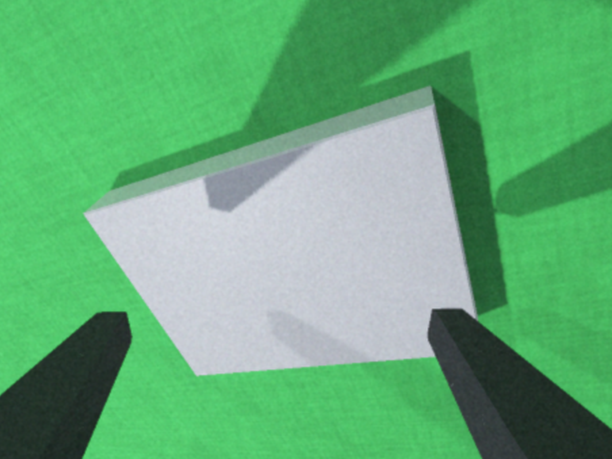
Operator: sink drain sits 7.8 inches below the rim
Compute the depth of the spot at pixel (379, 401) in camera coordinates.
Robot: About 9.2 inches
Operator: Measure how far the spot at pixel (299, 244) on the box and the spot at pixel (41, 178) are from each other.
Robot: About 5.1 inches
